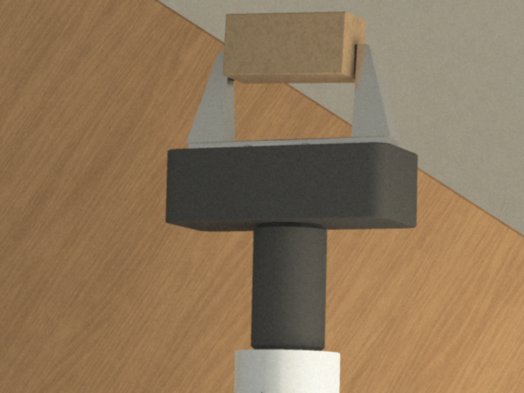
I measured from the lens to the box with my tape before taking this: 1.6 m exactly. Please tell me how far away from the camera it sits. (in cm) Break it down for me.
Distance from the camera = 160.0 cm (from the question)
Answer: 160.0 cm
